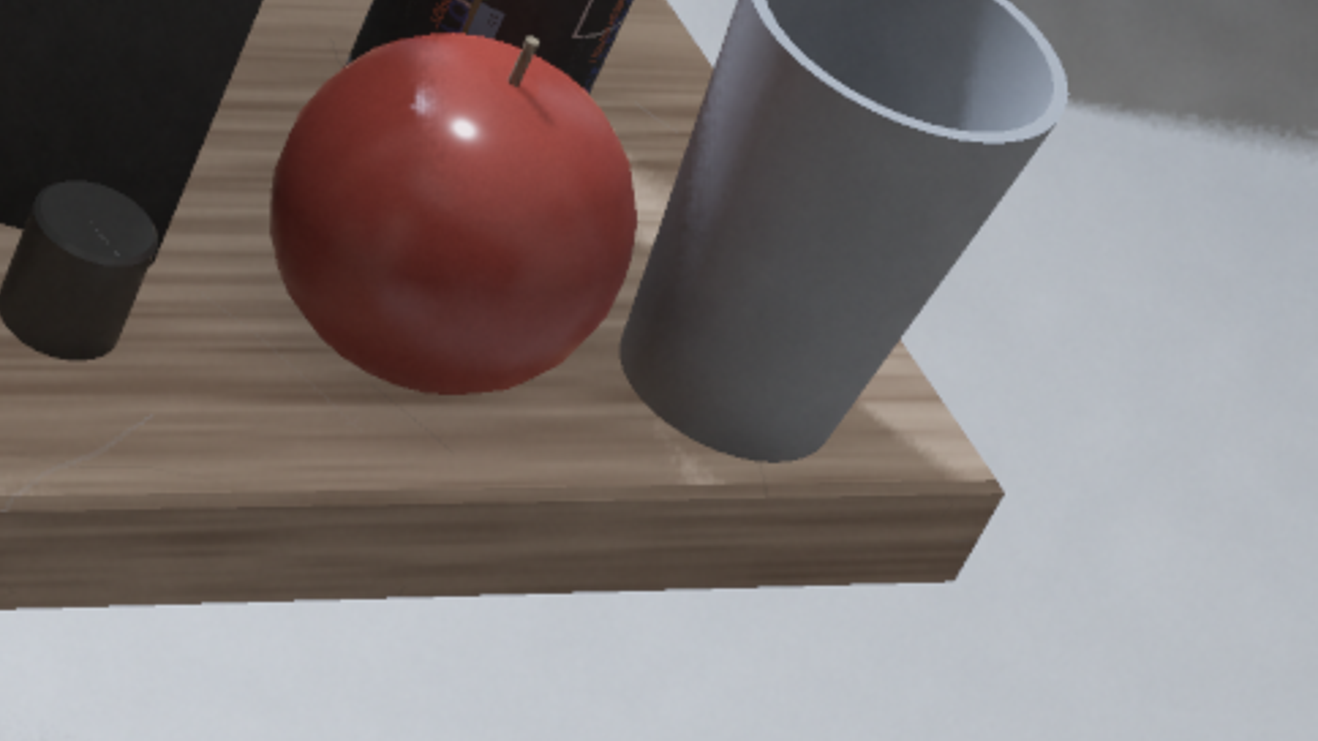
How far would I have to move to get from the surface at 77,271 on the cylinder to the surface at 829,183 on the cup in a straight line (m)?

0.144 m

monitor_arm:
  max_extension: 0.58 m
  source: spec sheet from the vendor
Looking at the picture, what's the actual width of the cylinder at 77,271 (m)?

0.024 m

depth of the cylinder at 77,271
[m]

0.886 m

